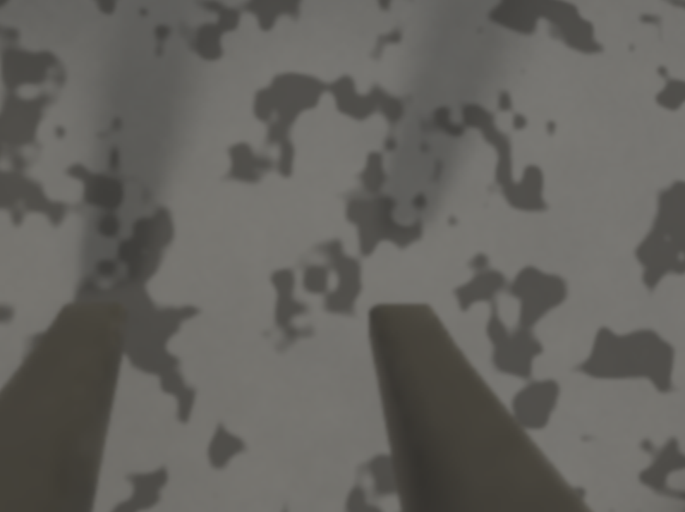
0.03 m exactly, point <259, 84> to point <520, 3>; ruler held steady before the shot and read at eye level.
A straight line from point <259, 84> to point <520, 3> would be 0.03 m long.
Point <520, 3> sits 0.12 m from the camera.
